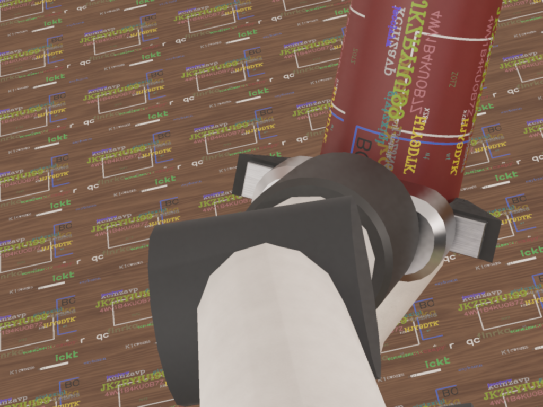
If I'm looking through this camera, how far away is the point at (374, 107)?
That's 896 millimetres.
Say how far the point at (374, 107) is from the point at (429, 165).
Estimated: 41 millimetres.
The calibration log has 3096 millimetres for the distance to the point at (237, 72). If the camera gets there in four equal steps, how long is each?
That would be 774 millimetres.
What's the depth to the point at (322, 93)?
3007 millimetres.
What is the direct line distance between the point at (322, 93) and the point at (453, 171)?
It comes to 2100 millimetres.
